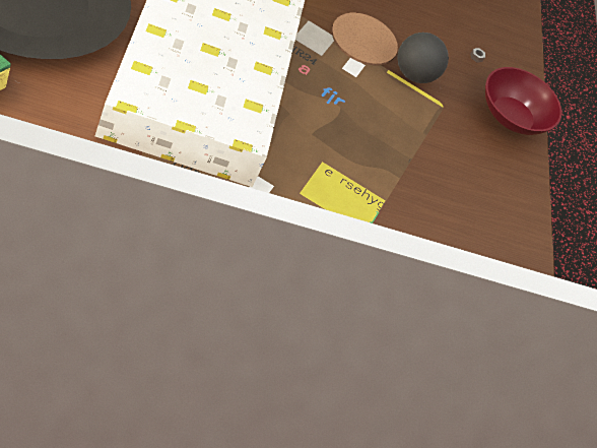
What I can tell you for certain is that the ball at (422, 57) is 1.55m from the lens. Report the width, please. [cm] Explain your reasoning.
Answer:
Distance = 155.0 cm, as given
Endpoints: (397, 57), (448, 57)
Span in pixels = 448 − 397 = 51 px
Focal length ≈ 1120 px
Real span = distance × span in pixels ÷ focal length = 155.0 × 51 ÷ 1120 = 7.1 cm
